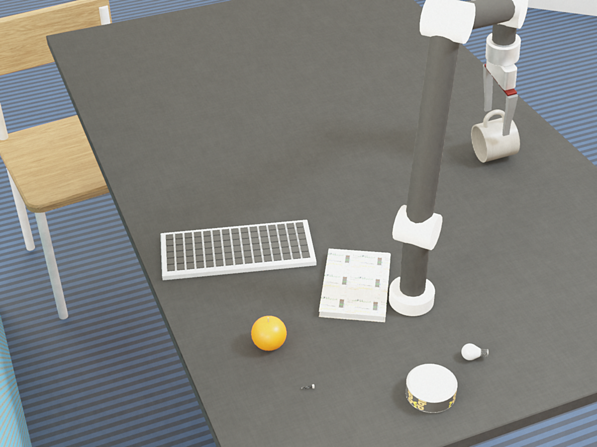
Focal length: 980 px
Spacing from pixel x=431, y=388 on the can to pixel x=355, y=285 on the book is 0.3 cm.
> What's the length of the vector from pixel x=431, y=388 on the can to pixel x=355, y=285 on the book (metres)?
It looks closer to 0.3 m, so I'd double-check that 0.3 cm.
